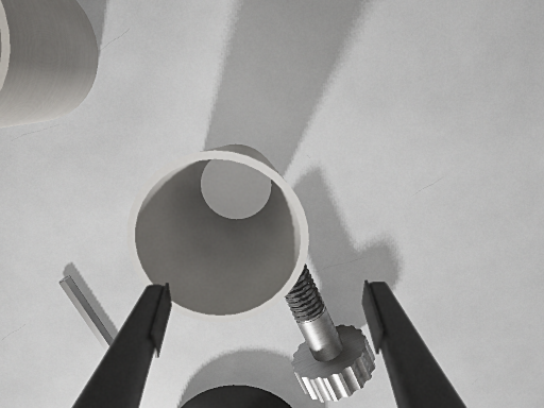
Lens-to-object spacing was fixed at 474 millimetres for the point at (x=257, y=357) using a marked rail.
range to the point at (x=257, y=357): 474 millimetres
